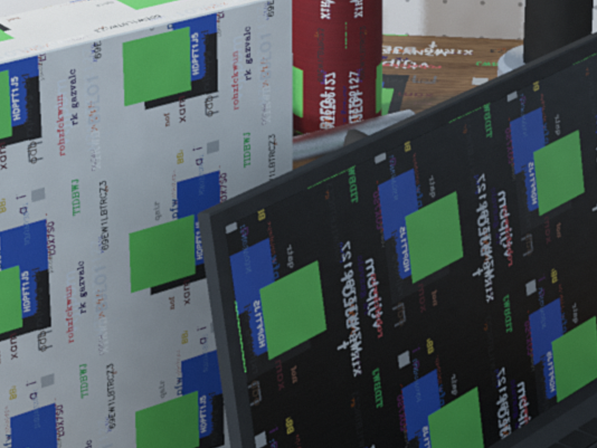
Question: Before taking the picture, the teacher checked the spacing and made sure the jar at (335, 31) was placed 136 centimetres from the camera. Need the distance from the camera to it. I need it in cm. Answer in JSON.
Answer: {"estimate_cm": 136}

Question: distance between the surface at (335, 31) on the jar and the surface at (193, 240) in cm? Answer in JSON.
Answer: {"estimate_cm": 42.2}

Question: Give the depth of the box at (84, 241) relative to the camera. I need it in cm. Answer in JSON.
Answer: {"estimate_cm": 92.7}

